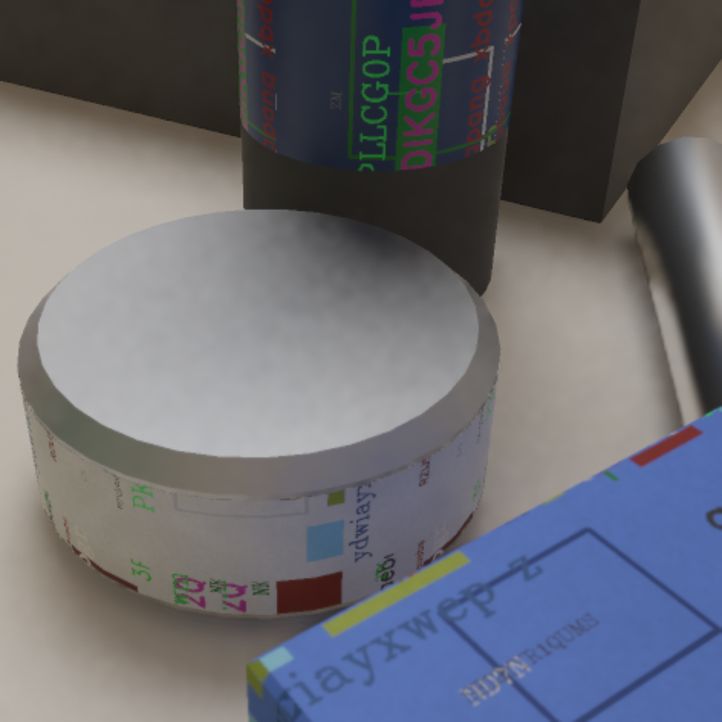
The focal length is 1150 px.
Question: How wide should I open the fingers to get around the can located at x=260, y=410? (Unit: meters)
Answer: 0.078

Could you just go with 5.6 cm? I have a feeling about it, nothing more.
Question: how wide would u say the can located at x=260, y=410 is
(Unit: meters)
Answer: 0.078

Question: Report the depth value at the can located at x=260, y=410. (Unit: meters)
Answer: 0.18

